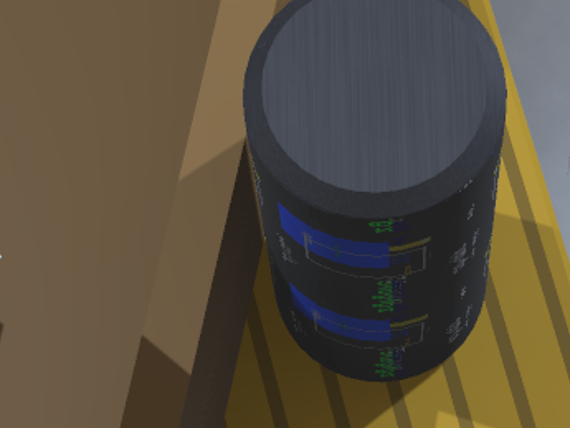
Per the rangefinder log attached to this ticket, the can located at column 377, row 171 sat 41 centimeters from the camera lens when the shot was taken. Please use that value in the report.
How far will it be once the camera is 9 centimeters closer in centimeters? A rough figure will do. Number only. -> 32
